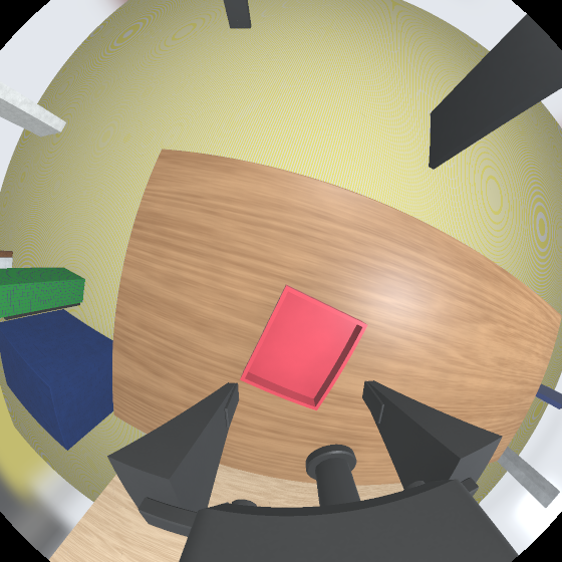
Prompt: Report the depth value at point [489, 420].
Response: Roughly 30.4cm.

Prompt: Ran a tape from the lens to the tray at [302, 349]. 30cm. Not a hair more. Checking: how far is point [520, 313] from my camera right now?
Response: The camera is 29.5cm from point [520, 313].

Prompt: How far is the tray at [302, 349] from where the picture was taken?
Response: That's 30cm.

